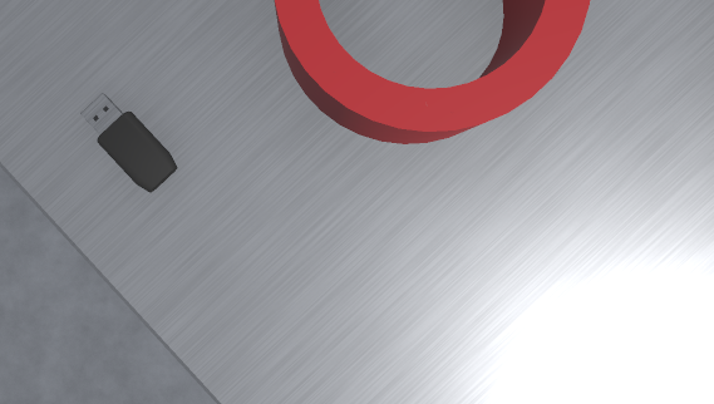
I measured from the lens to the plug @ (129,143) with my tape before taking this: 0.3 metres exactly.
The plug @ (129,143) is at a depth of 0.3 metres.
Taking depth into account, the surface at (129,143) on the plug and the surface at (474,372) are 0.201 metres apart.
